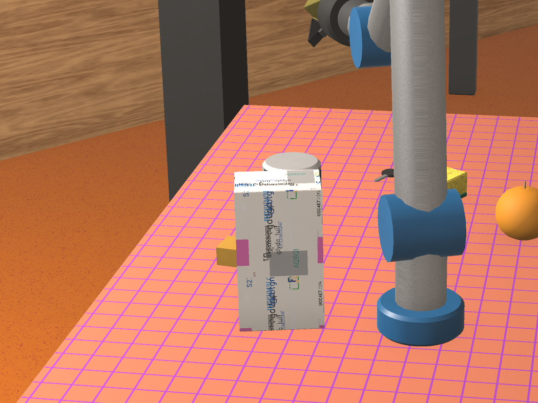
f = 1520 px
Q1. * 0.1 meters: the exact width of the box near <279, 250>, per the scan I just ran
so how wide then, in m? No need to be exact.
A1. 0.1 meters

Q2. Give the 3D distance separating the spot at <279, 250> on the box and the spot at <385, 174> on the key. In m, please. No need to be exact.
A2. 0.5 meters

